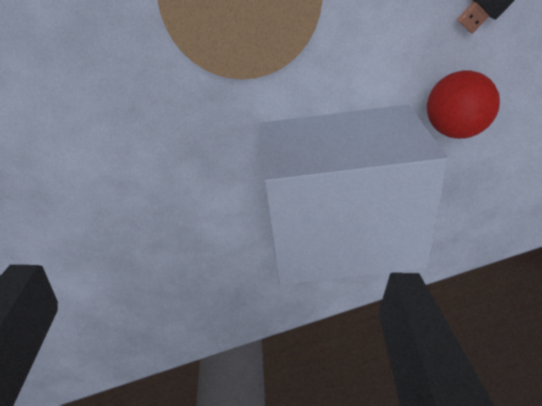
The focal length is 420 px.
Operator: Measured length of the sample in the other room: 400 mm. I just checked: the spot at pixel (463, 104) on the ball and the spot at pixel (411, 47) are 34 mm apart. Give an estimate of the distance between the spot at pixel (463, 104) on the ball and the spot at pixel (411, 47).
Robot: 34 mm.
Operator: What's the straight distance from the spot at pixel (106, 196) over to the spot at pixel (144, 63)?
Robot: 77 mm.
